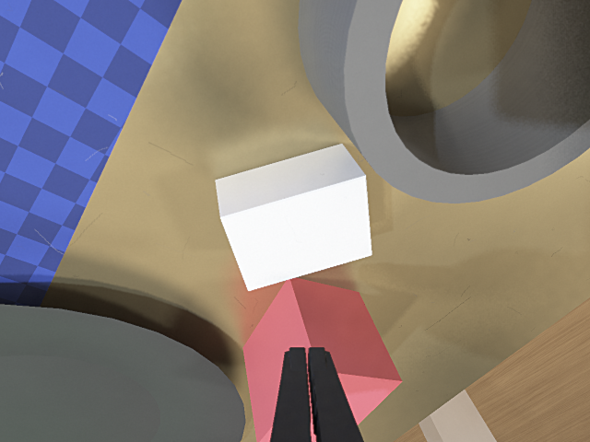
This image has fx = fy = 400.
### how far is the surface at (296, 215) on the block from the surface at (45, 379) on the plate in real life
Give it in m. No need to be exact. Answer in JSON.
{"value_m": 0.17}

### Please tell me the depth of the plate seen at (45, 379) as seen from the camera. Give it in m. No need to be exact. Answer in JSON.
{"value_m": 0.2}

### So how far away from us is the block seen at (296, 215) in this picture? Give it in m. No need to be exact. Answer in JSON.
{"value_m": 0.15}

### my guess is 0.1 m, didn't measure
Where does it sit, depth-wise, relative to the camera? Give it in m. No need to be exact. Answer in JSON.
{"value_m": 0.15}

